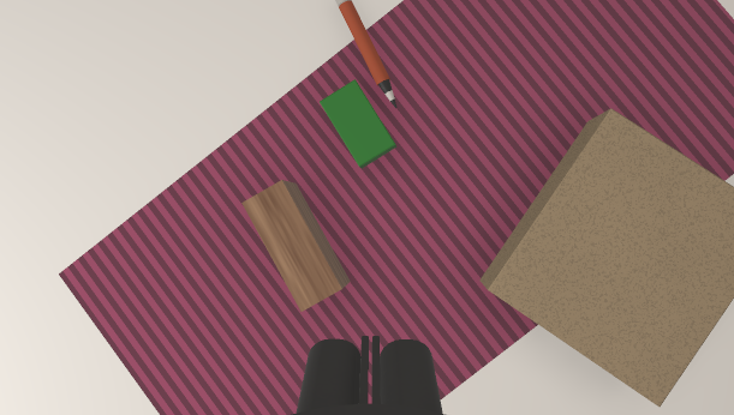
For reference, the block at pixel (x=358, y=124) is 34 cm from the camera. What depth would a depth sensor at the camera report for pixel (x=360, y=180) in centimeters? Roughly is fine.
35

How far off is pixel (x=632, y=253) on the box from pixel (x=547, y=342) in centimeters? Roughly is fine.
8

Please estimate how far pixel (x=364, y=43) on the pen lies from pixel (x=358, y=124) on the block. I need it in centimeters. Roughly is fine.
5

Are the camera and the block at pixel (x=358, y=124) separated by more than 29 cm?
Yep

